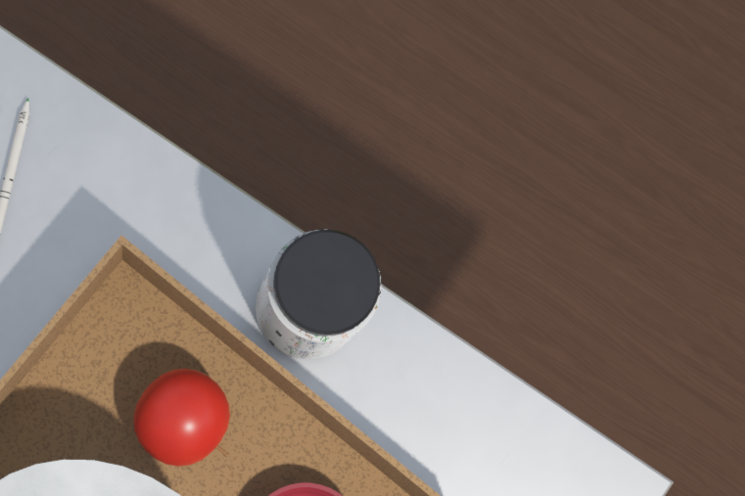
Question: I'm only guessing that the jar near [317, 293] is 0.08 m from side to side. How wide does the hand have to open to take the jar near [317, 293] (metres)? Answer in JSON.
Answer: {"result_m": 0.07}

